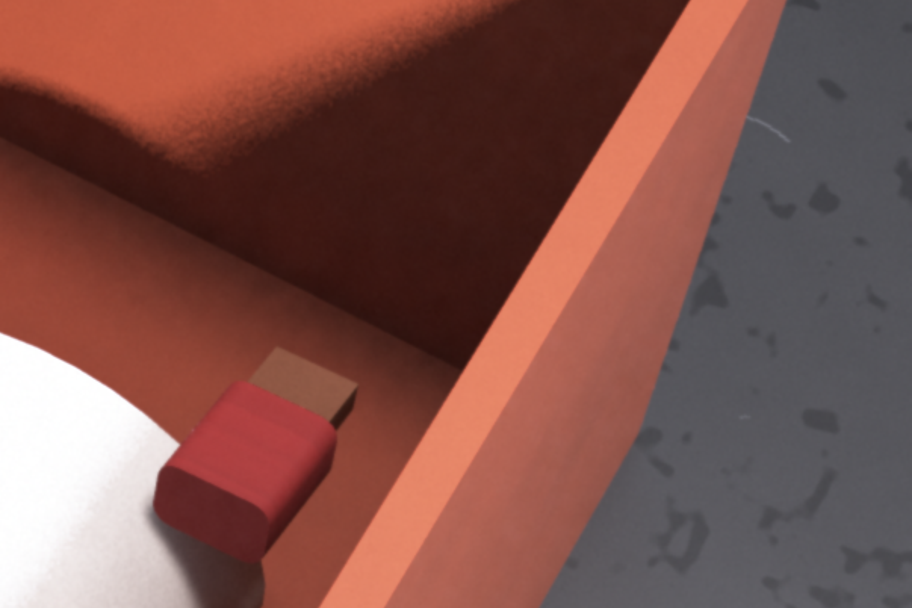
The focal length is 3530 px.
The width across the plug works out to 2.1 cm.
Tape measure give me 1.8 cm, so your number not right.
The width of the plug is 1.8 cm.
